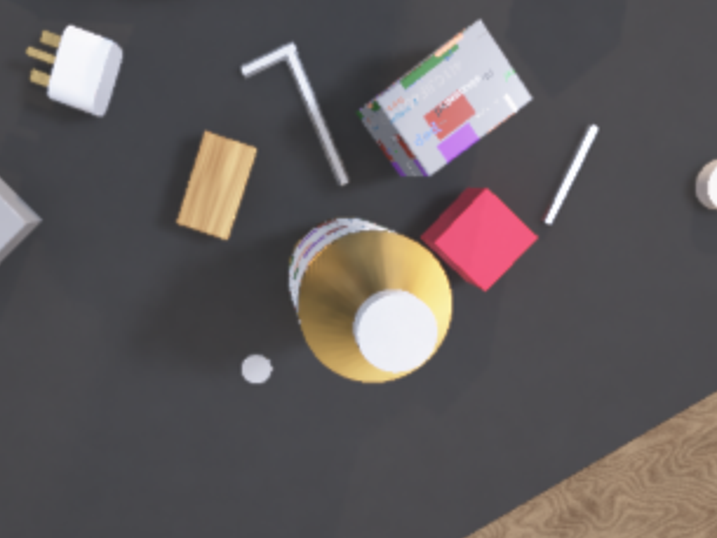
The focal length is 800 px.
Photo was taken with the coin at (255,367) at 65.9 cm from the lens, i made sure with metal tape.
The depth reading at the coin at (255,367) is 65.9 cm.
